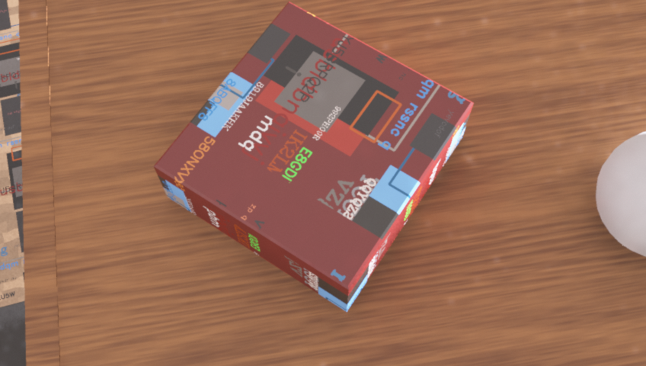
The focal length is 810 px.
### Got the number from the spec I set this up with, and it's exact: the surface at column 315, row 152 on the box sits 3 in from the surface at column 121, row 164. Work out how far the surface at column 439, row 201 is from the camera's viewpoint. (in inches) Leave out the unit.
11.4

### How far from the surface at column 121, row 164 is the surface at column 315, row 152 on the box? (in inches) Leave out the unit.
3

